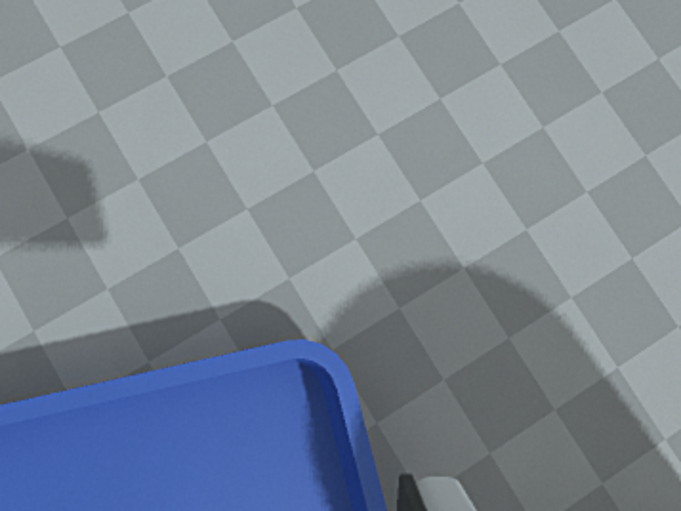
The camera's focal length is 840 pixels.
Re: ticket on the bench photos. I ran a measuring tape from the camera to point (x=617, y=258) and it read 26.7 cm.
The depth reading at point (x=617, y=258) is 26.7 cm.
